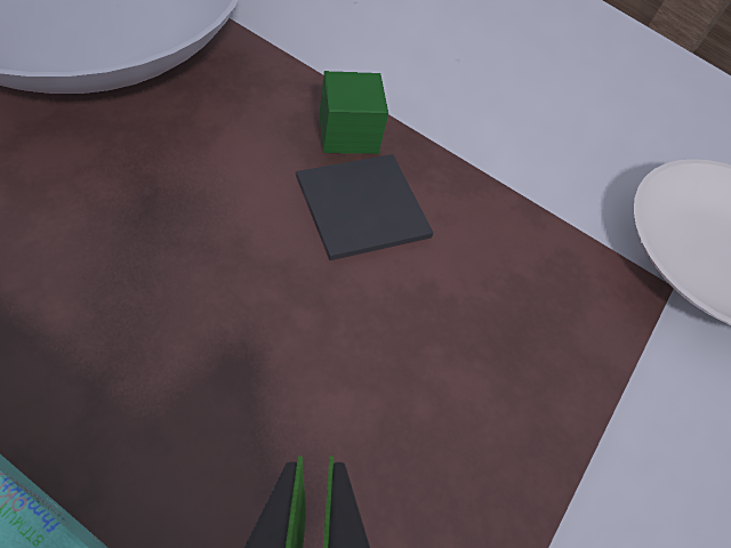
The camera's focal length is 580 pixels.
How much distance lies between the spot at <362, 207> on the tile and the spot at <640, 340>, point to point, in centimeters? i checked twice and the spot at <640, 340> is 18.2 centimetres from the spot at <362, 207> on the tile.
18.2
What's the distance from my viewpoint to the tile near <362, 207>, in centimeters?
36.2
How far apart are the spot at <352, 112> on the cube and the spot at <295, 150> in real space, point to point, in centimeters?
5
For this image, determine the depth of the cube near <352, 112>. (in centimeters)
36.1
